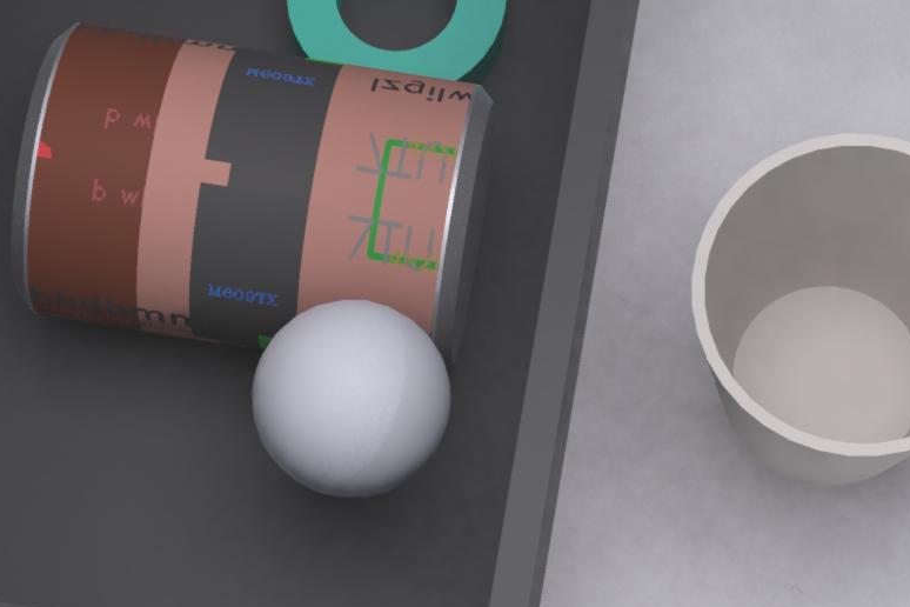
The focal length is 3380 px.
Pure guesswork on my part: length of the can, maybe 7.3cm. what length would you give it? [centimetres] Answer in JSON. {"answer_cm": 11.6}
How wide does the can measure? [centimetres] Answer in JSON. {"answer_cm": 7.3}
